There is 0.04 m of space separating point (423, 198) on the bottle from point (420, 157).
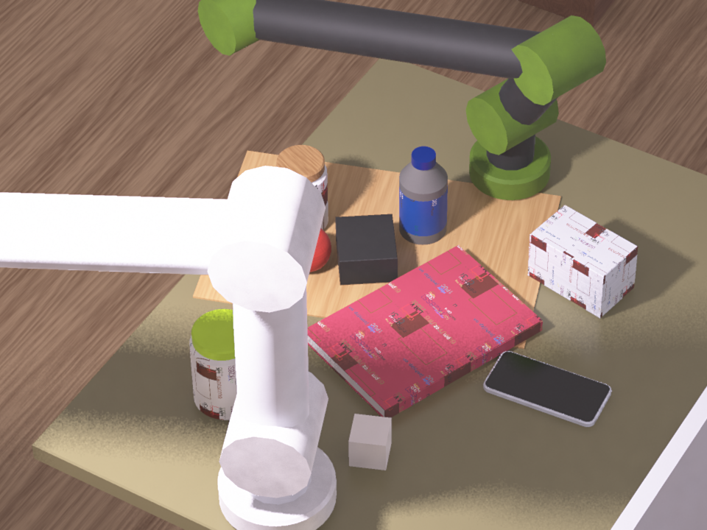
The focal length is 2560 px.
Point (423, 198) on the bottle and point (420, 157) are 0.04 m apart.
